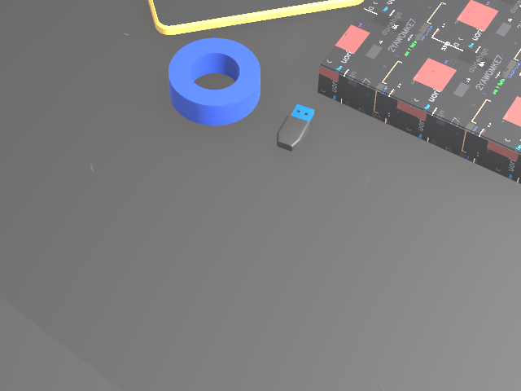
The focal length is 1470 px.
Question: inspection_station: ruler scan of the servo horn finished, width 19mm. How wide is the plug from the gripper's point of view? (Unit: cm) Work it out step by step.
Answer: Depth ≈ 91.4 cm
Endpoints: (284, 121), (306, 133)
Apparent size = √((306 − 284)² + (133 − 121)²) = 25 px
Actual size = depth × apparent size / focal length = 91.4 × 25 / 1470 = 1.6 cm
